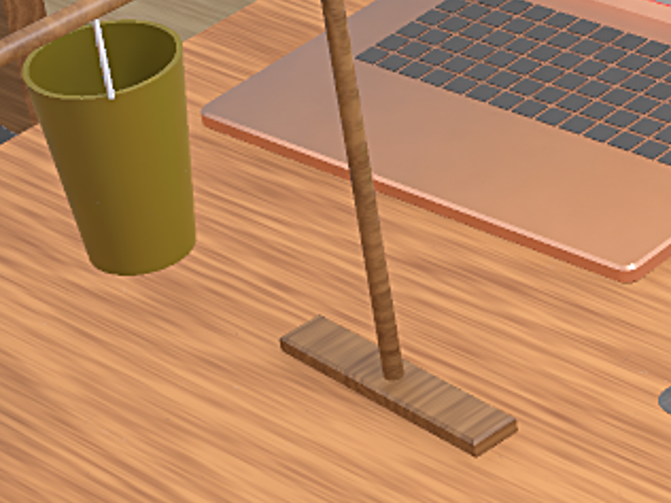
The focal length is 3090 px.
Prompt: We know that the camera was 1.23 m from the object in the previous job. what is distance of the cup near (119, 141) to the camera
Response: 1.47 m

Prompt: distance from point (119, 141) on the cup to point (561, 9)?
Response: 0.56 m

